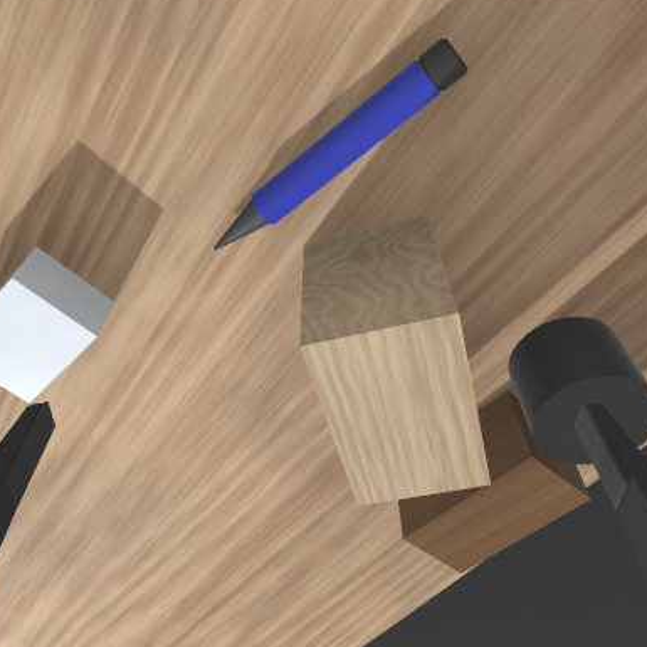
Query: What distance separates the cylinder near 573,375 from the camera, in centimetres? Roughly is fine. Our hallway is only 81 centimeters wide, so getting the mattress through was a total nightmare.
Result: 19 centimeters
